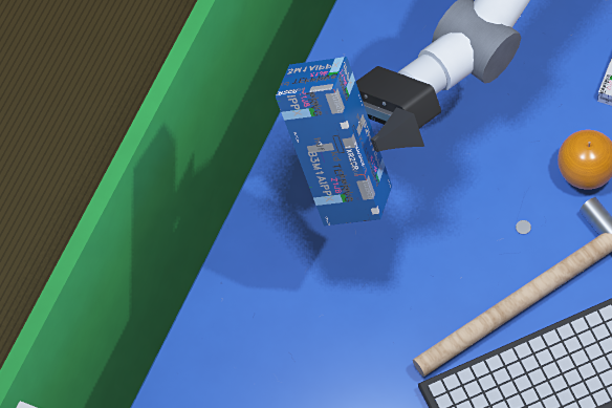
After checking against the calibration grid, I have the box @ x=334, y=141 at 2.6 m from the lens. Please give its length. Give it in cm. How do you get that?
Depth ~ 260.0 cm (as stated)
Opposite edges: (306, 62), (361, 220)
Span in the image = sqrt((361 - 306)**2 + (220 - 62)**2) = 167 px
Focal length ~ 2310 px
Actual span = depth * span in the image / focal length = 260.0 * 167 / 2310 = 18.8 cm
